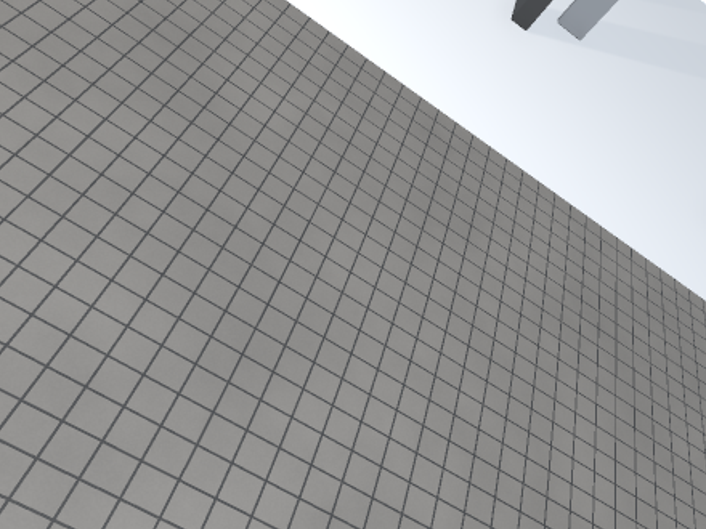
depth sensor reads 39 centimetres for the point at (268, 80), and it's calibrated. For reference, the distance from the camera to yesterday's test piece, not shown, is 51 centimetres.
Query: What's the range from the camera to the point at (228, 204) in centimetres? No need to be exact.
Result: 33 centimetres
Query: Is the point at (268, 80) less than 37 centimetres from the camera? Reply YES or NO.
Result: NO
